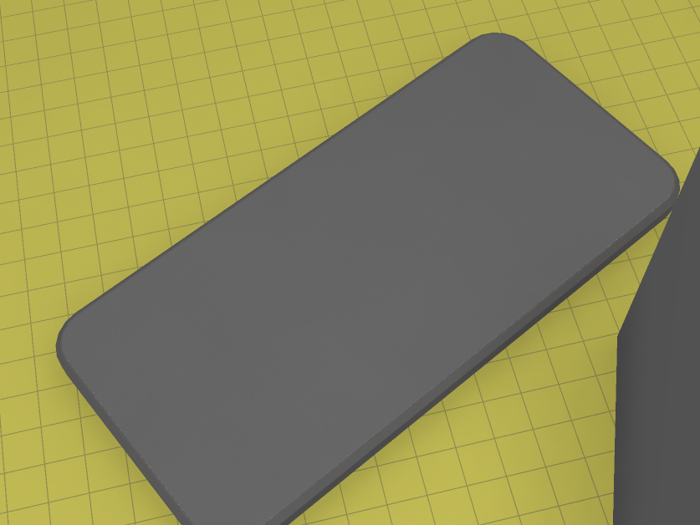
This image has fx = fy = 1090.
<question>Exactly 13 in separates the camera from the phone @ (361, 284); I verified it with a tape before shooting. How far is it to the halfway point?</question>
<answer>6.5 in.</answer>
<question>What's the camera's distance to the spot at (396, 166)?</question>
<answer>13.8 in.</answer>
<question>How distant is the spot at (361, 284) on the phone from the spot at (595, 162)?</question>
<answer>3.4 in.</answer>
